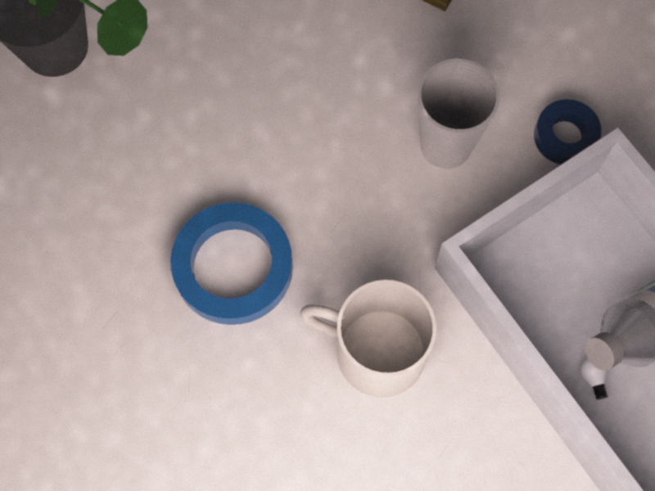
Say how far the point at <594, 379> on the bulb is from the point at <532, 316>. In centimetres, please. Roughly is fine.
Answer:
about 8 cm
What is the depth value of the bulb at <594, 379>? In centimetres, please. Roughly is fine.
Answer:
about 94 cm
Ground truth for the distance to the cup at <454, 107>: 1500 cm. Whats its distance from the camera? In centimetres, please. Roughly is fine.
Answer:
Roughly 102 cm. The 1500 cm figure must have the wrong number or unit.
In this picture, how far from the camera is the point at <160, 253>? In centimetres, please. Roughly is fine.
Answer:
about 101 cm
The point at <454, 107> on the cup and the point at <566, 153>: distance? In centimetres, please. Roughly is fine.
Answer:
about 12 cm
